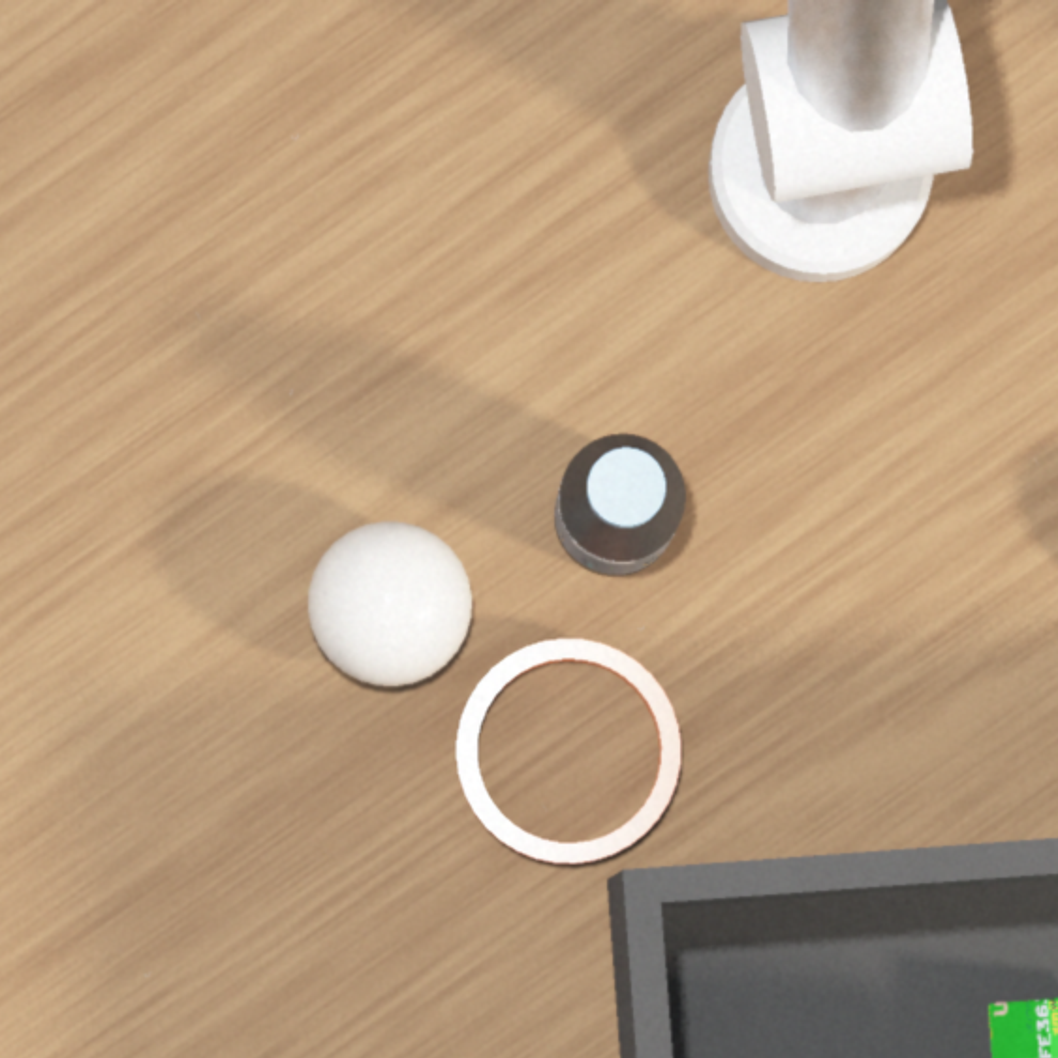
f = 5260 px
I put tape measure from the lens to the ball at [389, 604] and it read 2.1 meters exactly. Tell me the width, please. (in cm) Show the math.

Depth = 210.0 cm (given)
Edges: (309, 603), (470, 603)
Apparent size = 470 - 309 = 161 px
Physical size = depth * apparent size / focal length = 210.0 * 161 / 5260 = 6.4 cm
